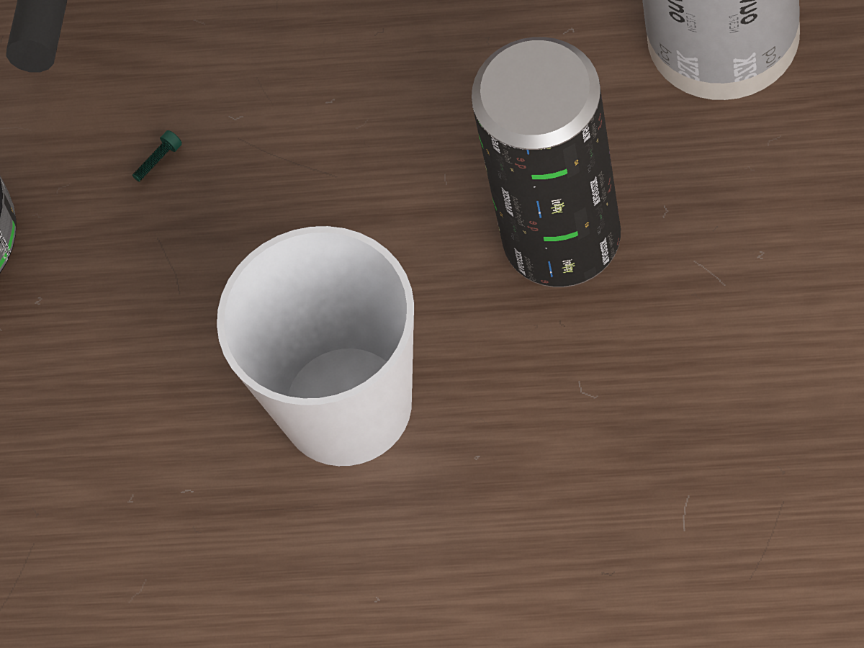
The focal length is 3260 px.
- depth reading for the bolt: 1.49 m
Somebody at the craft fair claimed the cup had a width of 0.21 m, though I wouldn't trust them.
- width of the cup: 0.08 m
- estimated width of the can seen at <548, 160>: 0.05 m
